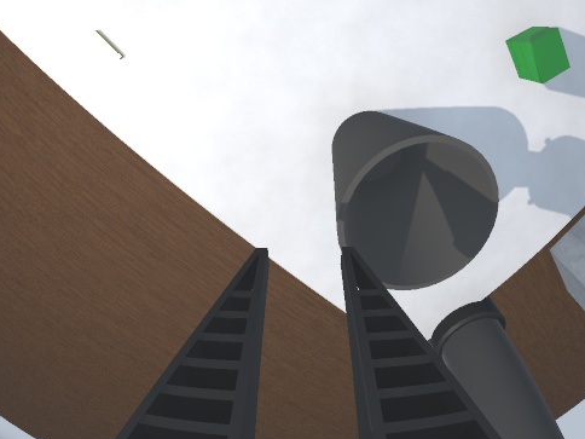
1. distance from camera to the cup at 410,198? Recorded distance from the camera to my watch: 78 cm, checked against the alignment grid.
21.6 cm
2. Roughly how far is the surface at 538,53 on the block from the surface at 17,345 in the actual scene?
270.9 cm
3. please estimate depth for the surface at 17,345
168.3 cm
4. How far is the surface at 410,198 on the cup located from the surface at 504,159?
11.4 cm
